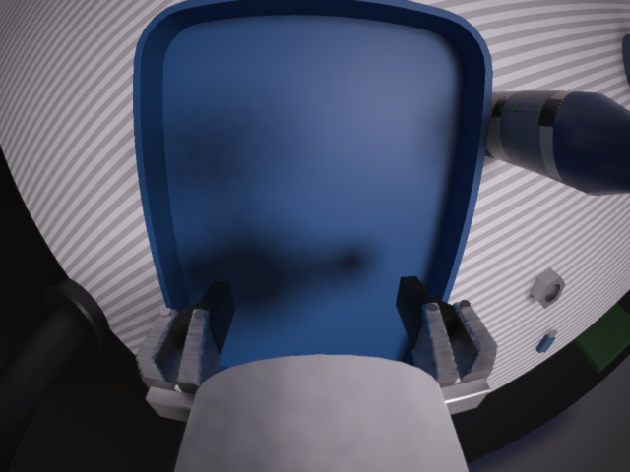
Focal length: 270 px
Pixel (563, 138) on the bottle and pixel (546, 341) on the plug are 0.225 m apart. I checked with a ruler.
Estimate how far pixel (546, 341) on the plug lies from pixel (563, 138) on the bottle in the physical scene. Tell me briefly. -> From pixel (563, 138) on the bottle to pixel (546, 341) on the plug it is 0.225 m.
